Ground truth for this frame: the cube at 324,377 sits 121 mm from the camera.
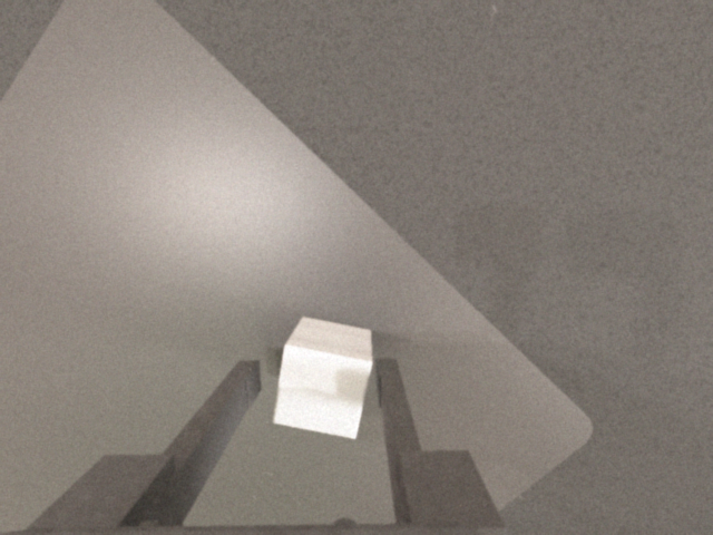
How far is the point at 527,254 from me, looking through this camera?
approx. 146 mm
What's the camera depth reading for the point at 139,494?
approx. 66 mm
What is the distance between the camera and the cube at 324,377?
121 mm
